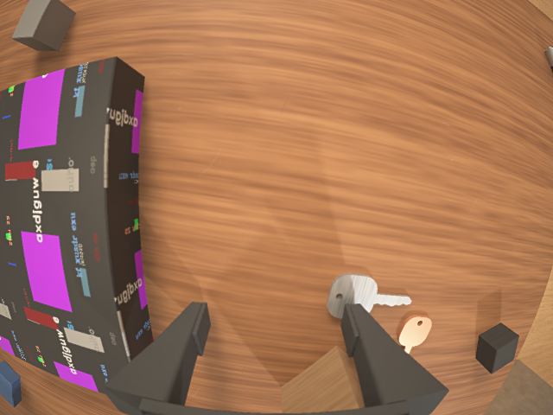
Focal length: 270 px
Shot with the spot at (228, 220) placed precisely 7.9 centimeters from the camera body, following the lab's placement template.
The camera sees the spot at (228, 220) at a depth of 7.9 centimeters.
